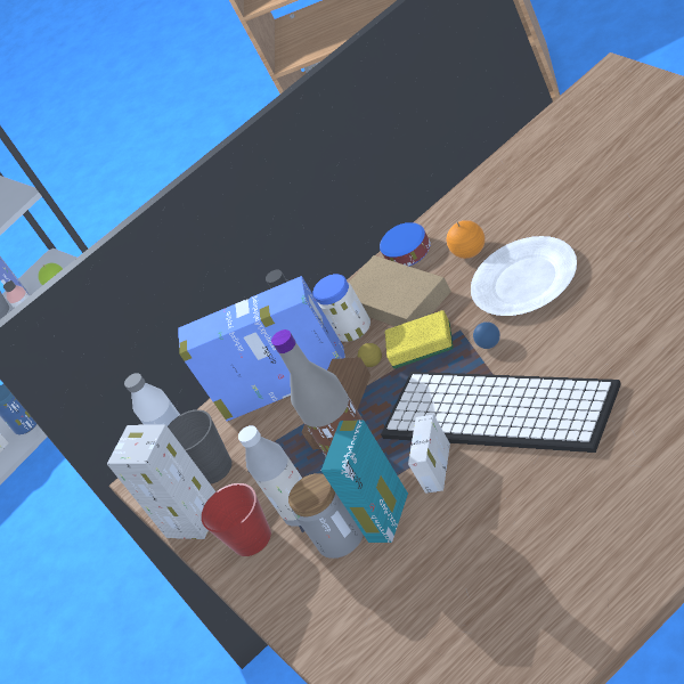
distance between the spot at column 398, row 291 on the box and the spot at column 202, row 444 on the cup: 0.43 m
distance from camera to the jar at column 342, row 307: 2.41 m
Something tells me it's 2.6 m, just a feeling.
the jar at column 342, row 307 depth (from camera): 2.41 m
